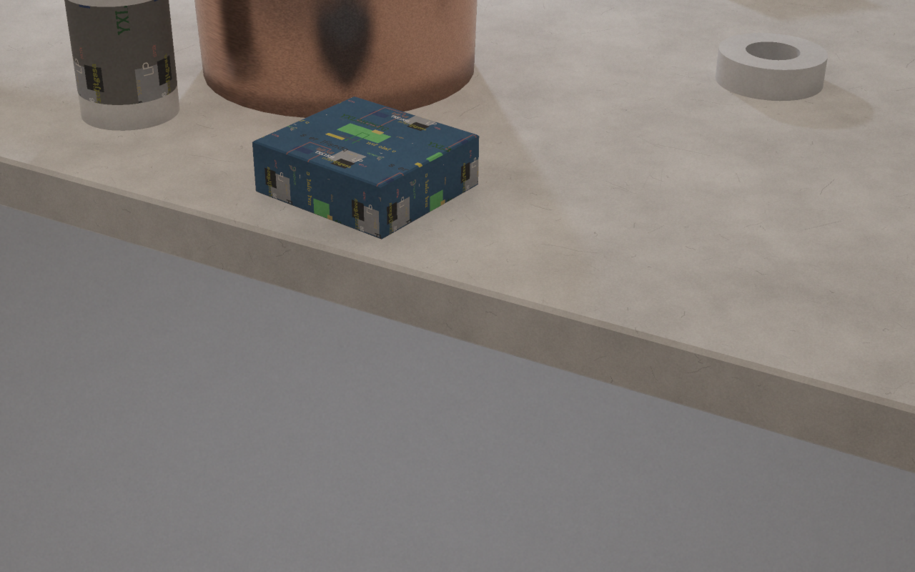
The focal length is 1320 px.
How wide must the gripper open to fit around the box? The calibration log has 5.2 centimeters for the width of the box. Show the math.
True size = 5.2 cm (as stated)
So the width is 5.2 cm.
